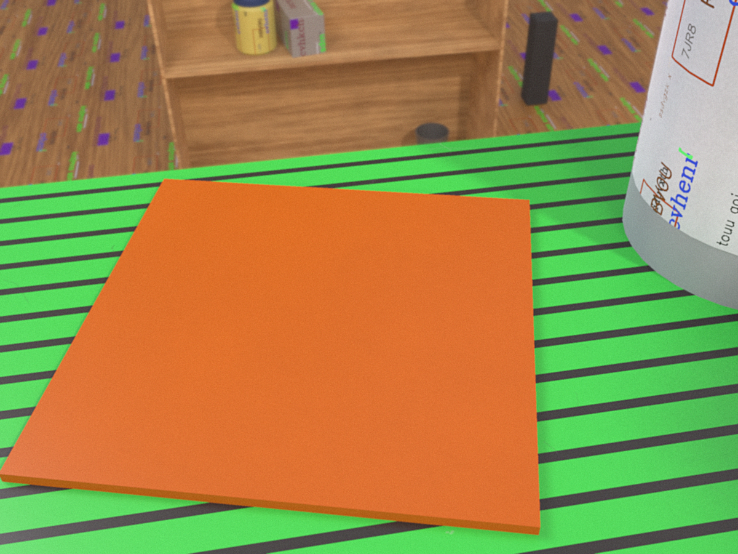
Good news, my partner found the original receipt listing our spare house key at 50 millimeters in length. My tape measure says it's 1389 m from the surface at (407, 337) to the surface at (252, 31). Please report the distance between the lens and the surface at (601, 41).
2267 millimeters
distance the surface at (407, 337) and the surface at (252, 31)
Roughly 1389 millimeters. The 1389 m figure must have the wrong number or unit.
